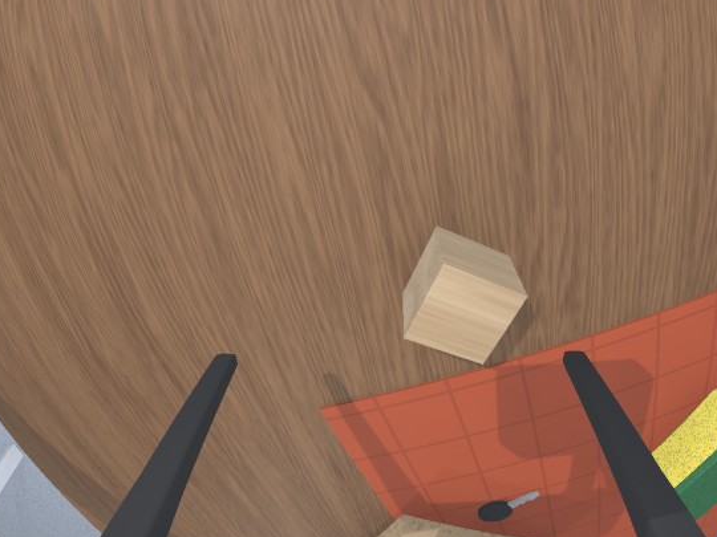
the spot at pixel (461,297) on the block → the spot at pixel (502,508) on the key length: 19.5 centimeters
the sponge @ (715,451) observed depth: 18.5 centimeters
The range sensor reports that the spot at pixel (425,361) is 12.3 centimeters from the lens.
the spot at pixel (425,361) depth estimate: 12.3 centimeters
